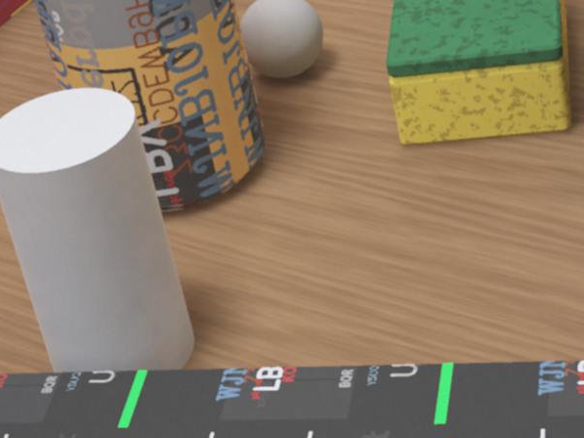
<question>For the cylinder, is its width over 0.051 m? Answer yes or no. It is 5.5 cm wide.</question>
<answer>Yes.</answer>
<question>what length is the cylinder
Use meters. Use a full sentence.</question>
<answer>The overall length of the cylinder works out to 0.106 m.</answer>
